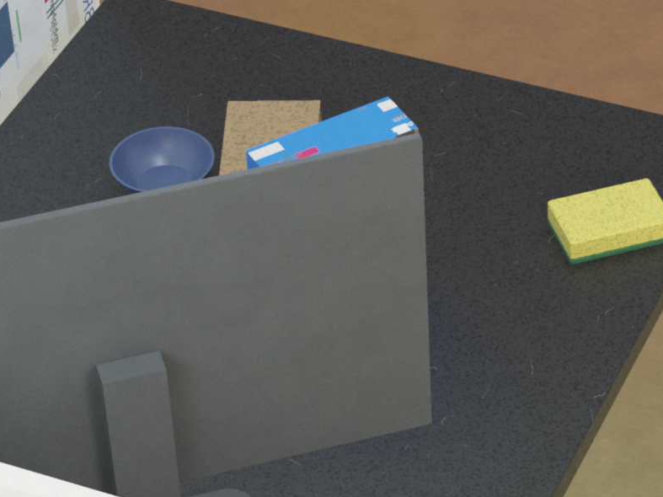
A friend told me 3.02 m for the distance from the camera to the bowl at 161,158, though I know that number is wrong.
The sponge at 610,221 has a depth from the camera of 3.02 m.
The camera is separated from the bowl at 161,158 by 3.16 m.
